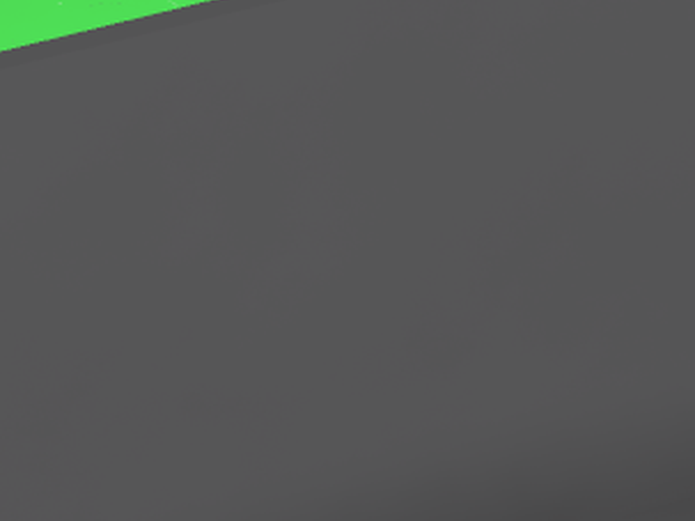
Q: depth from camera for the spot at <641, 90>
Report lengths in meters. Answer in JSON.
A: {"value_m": 1.34}
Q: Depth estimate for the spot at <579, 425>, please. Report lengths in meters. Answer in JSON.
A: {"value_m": 1.38}
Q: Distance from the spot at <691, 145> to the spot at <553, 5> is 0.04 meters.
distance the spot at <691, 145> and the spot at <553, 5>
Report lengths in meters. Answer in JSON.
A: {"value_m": 0.04}
